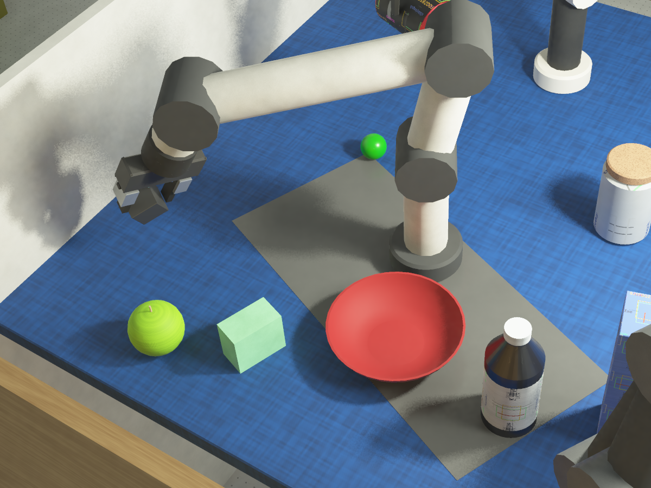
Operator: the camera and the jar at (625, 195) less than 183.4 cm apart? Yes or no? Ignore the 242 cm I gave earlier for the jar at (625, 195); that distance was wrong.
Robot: yes
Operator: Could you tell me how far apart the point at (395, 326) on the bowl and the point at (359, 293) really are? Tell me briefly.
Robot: Roughly 6.5 cm in a straight line.
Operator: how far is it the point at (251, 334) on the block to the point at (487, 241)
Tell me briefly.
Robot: That's roughly 37.7 cm.
